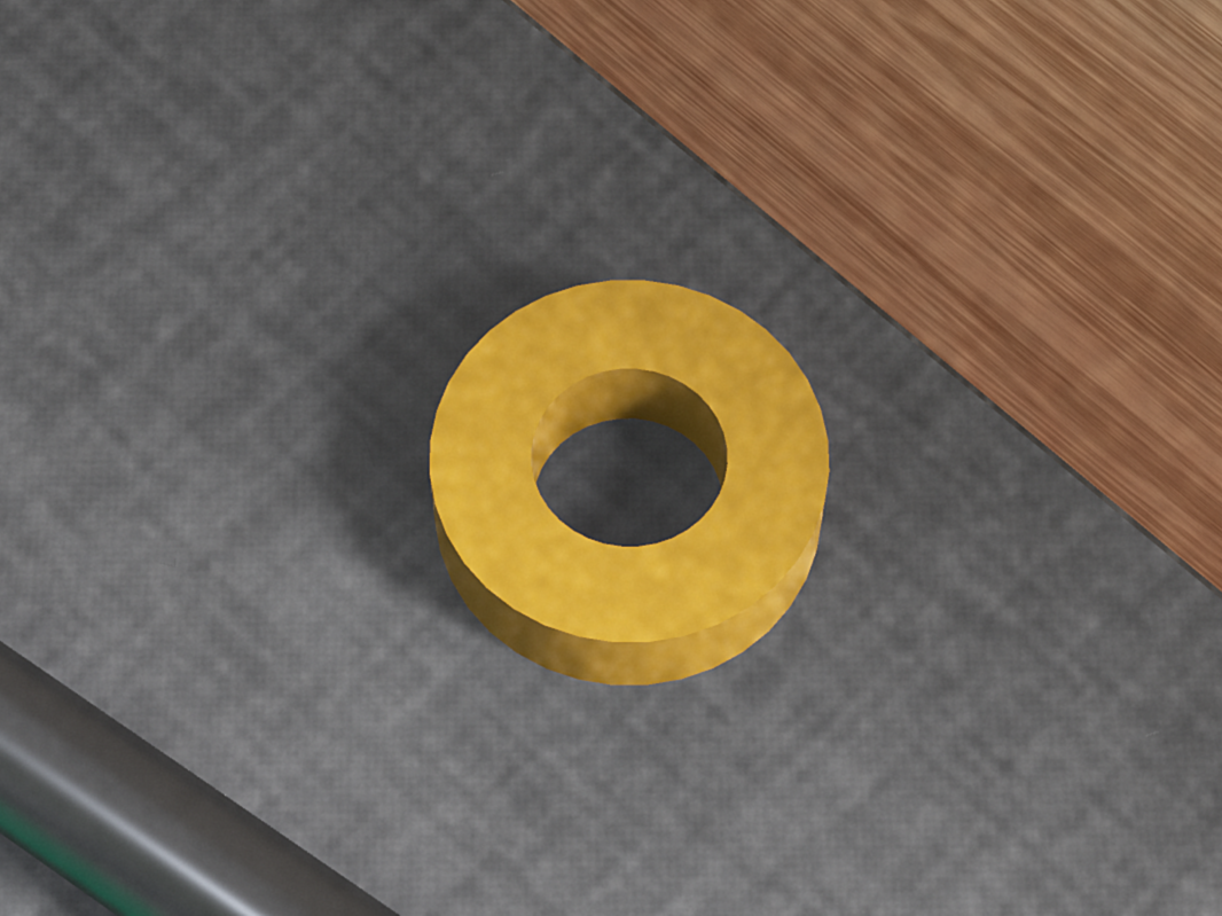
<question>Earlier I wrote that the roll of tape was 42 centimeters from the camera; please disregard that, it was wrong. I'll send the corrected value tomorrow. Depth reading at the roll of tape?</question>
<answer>Close to 53.6 centimeters.</answer>
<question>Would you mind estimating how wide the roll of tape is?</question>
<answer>My estimate is 6.4 centimeters.</answer>
